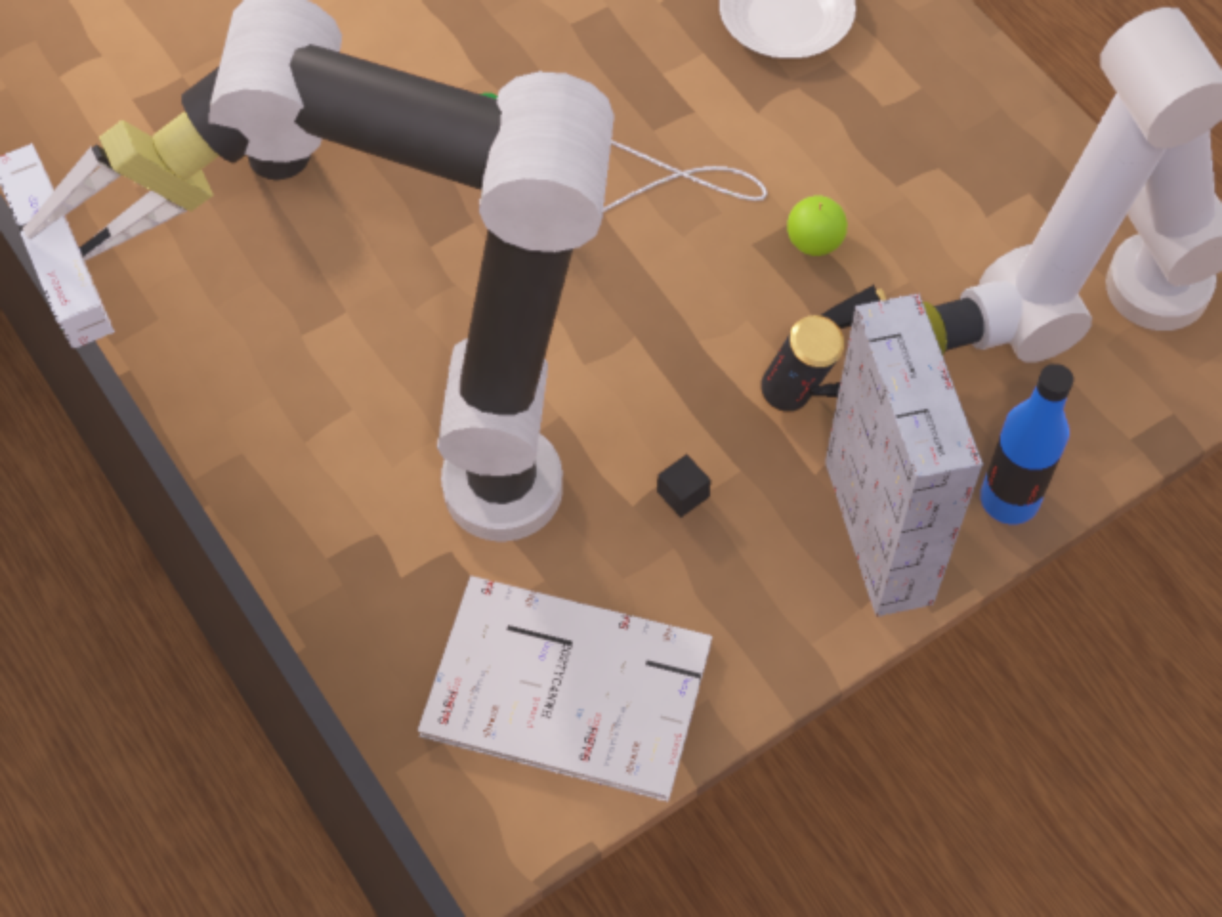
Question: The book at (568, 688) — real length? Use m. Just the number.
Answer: 0.24

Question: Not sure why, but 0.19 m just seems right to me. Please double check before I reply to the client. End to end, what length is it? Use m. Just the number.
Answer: 0.24

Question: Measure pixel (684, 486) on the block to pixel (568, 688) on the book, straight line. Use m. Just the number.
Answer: 0.23

